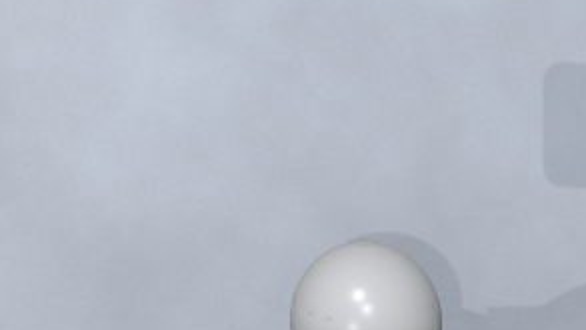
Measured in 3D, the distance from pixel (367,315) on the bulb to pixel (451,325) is 2 in.
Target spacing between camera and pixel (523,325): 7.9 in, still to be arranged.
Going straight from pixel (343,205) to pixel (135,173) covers 2.2 in.
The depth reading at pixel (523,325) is 7.5 in.
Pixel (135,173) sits 7 in from the camera.
